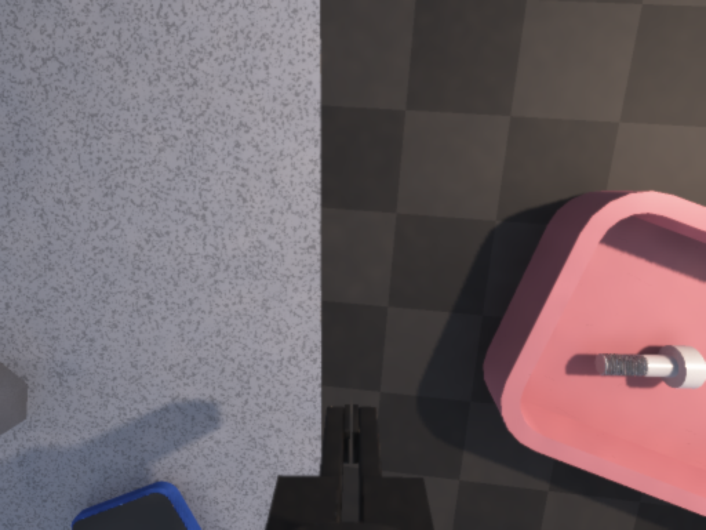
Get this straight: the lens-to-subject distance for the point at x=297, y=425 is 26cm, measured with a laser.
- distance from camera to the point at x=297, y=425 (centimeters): 26
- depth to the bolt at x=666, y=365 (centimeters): 21
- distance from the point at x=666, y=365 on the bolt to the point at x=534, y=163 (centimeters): 13
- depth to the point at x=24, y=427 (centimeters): 28
